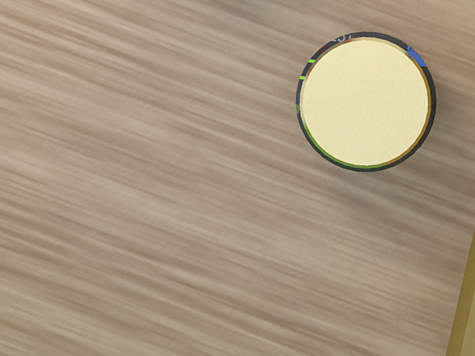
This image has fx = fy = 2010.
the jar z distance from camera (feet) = 4.1
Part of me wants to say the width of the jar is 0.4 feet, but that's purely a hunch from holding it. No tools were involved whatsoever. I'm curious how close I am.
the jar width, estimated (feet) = 0.3
